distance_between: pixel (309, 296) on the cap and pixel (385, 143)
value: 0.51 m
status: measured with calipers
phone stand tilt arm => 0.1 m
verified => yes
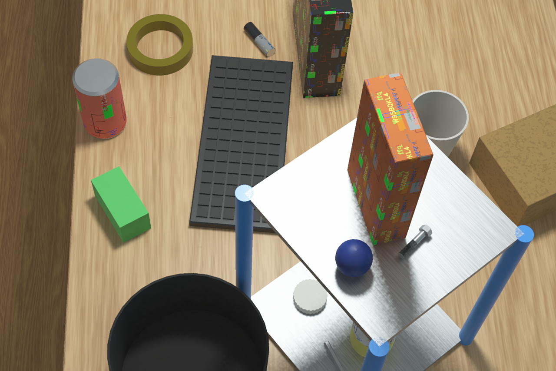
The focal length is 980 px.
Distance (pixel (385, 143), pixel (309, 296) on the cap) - 0.51 m.
